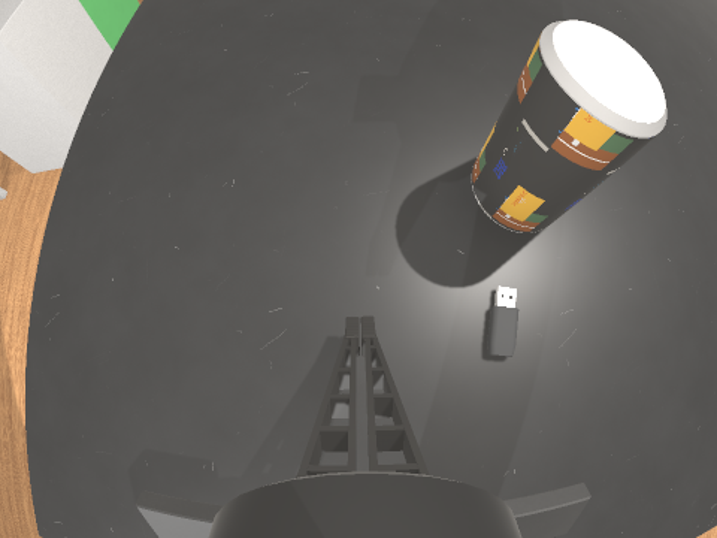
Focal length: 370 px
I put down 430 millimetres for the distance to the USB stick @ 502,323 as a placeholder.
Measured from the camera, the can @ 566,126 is 121 millimetres away.
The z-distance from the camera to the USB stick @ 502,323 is 197 millimetres.
